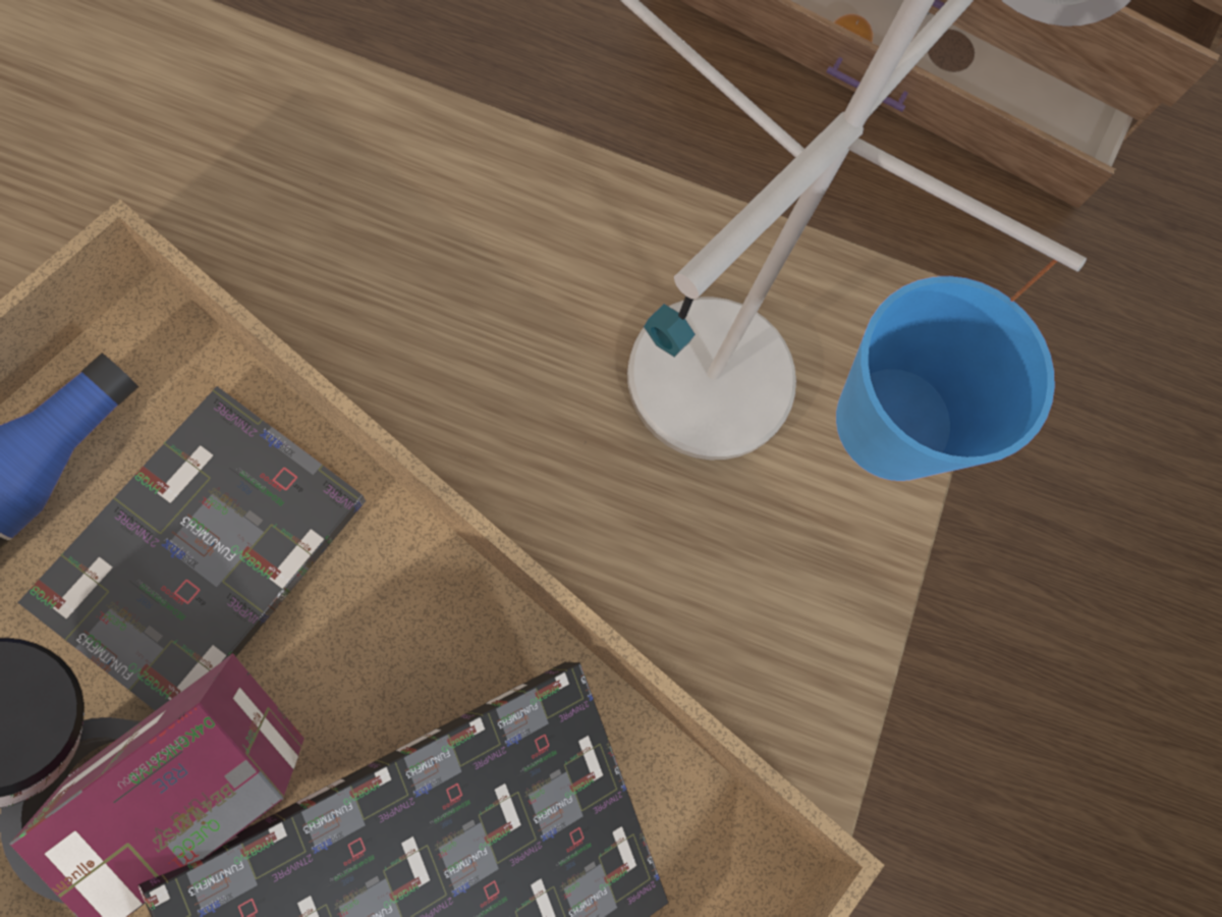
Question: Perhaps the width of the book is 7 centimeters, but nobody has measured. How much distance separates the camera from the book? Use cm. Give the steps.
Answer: Actual size ≈ 12.3 cm
Edge pixels: (120, 490), (270, 616)
Apparent size = √((270 - 120)² + (616 - 490)²) = 196 px
Focal length ≈ 1070 px
Depth = focal length · actual size / apparent size = 1070 · 12.3 / 196 = 67.1 cm
